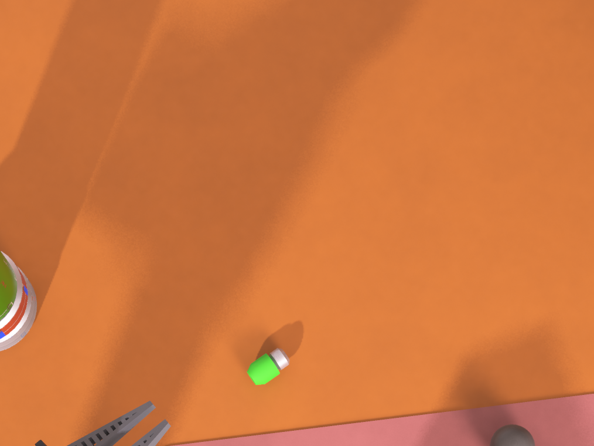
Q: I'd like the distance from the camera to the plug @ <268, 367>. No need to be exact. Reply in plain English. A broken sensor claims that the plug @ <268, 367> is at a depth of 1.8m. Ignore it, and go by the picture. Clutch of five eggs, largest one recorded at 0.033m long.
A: The distance between the lens and the plug @ <268, 367> is 1.6m.
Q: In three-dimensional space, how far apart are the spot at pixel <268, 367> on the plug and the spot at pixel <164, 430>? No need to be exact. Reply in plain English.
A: Between the spot at pixel <268, 367> on the plug and the spot at pixel <164, 430>, the distance is 0.3m.
